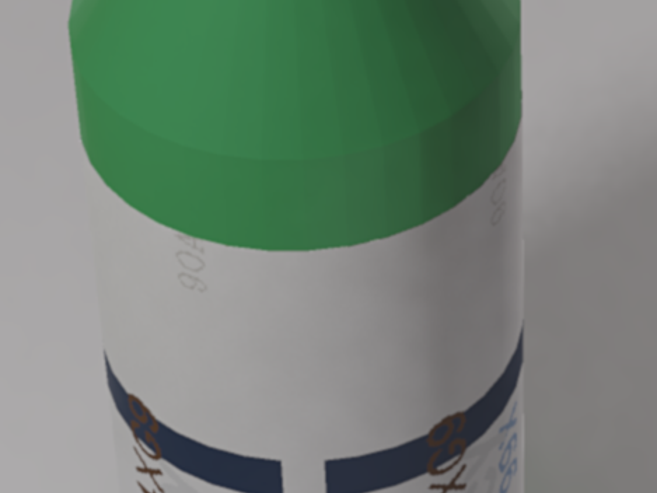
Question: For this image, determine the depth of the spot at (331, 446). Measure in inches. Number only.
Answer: 21.4

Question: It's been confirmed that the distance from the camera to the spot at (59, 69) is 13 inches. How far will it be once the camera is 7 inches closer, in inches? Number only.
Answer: 6

